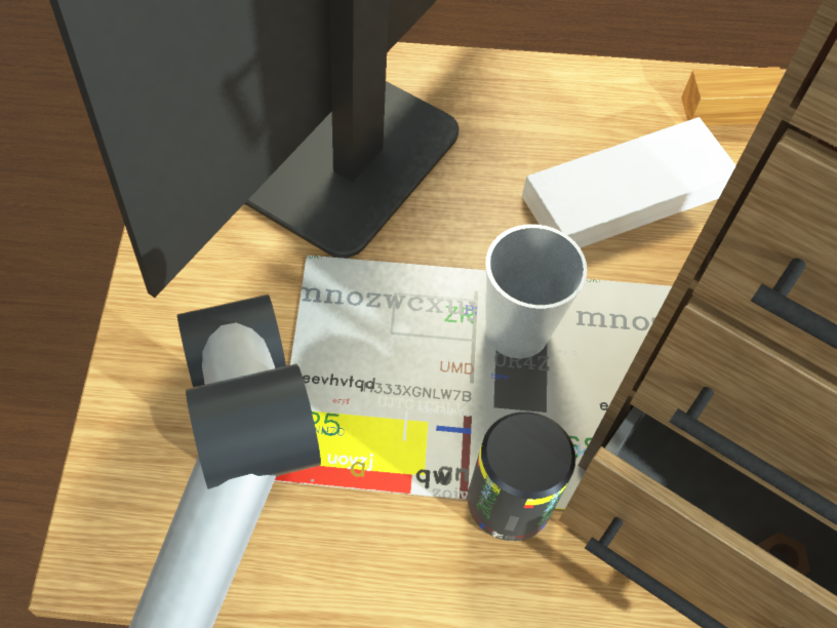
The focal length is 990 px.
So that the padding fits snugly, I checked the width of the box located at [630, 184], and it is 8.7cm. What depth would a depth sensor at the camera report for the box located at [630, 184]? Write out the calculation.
Real size ≈ 8.7 cm (as stated)
Endpoints: (616, 146), (643, 224)
Apparent size = √((643 - 616)² + (224 - 146)²) = 83 px
Distance from the camera = focal length · real size / apparent size = 990 · 8.7 / 83 = 103.8 cm
